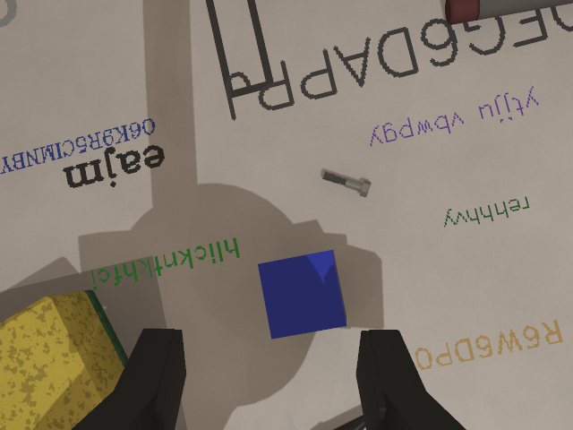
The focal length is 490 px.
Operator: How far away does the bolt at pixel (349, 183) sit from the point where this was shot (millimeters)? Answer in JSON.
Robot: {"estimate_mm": 212}
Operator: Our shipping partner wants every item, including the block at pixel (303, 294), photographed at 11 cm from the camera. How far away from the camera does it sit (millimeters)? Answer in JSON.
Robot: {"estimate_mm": 187}
